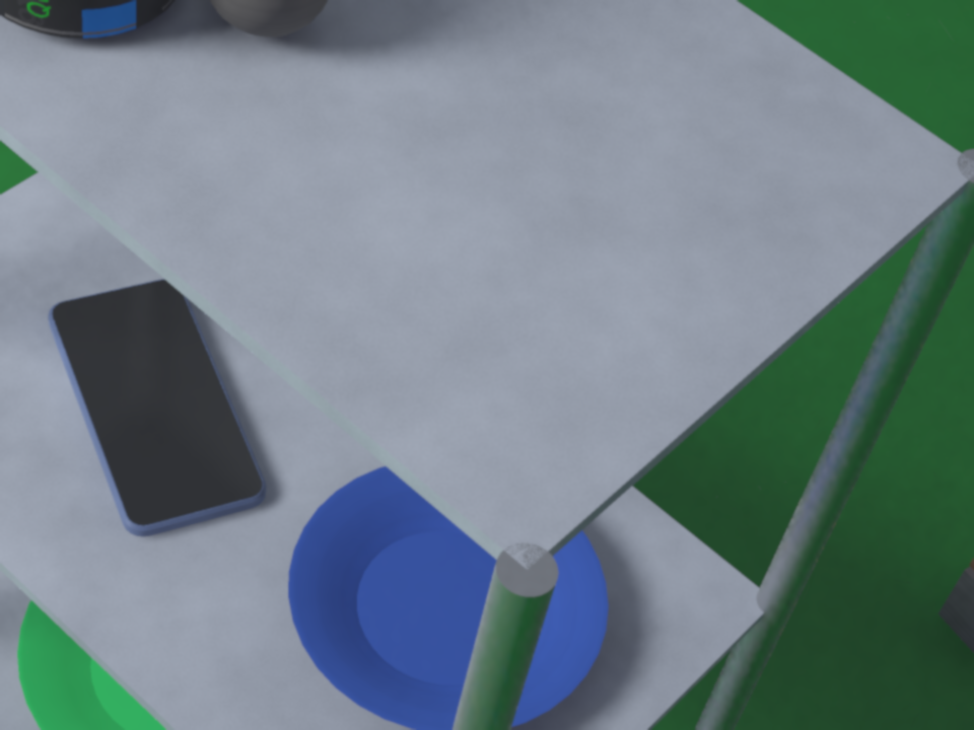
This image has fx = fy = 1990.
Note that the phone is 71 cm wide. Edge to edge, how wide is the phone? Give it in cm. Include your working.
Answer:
71 cm can't be right, so I'll go by the picture.
Distance from the camera ≈ 97.0 cm
Edges: (88, 430), (223, 380)
Size in pixels = √((223 - 88)² + (430 - 380)²) = 144 px
Physical size = distance from the camera · size in pixels / focal length = 97.0 · 144 / 1990 = 7.0 cm
